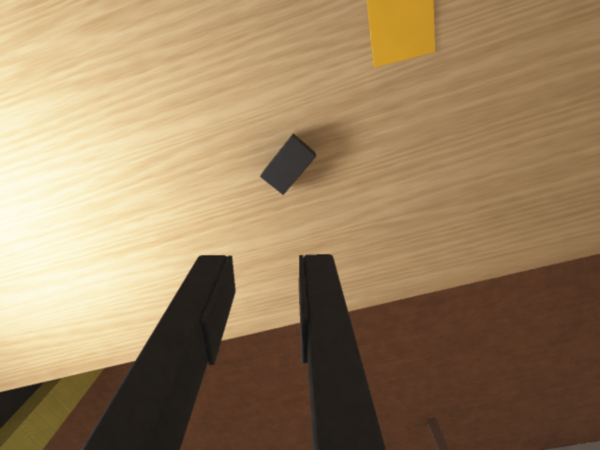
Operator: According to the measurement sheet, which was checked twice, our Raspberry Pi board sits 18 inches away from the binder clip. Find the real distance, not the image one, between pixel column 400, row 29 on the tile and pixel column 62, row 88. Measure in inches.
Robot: Approximately 14 inches.
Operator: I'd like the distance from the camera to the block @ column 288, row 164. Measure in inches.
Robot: Approximately 12 inches.
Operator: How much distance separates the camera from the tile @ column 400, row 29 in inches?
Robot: Approximately 11 inches.
